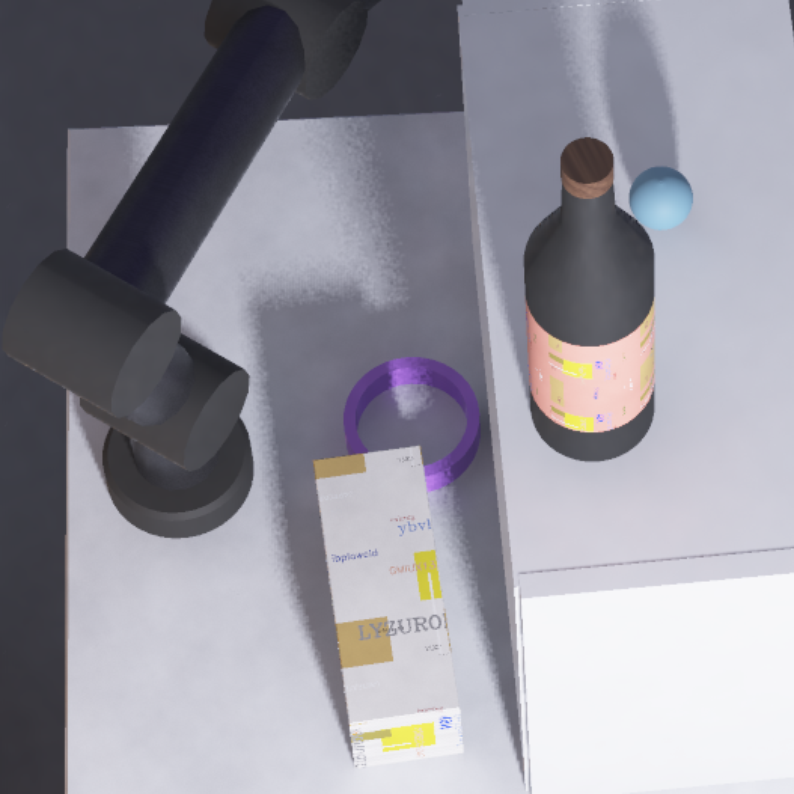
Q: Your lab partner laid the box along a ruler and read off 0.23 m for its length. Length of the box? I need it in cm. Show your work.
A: Physical span = 23.0 cm (given)
So the length is 23.0 cm.
